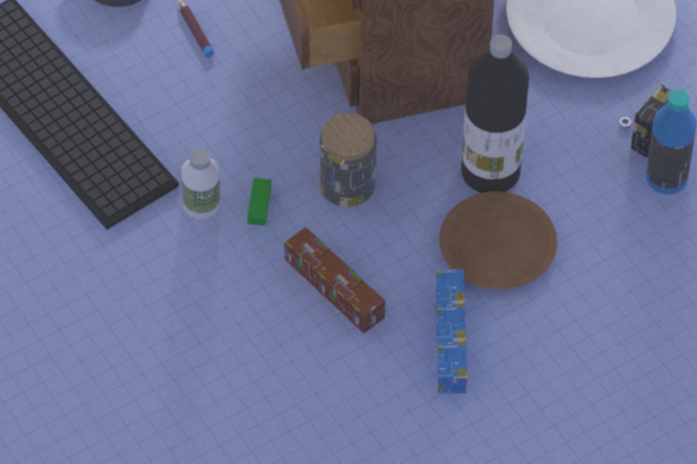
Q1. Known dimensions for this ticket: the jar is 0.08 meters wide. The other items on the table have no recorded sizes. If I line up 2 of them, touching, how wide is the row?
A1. Going by the figure you gave, it's 0.16 meters.

